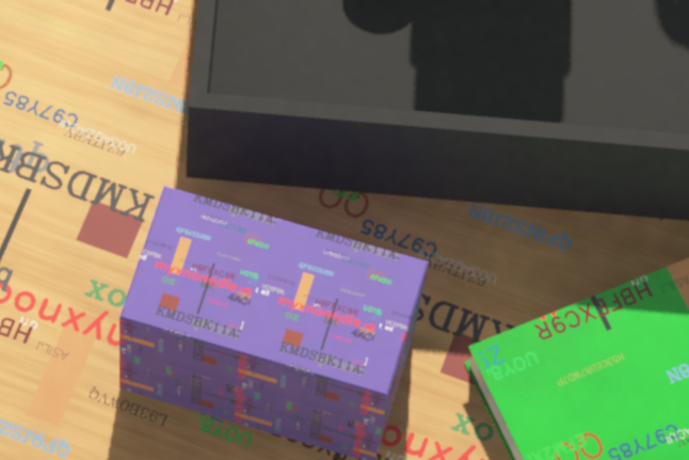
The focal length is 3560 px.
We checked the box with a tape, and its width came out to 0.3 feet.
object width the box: 0.3 feet
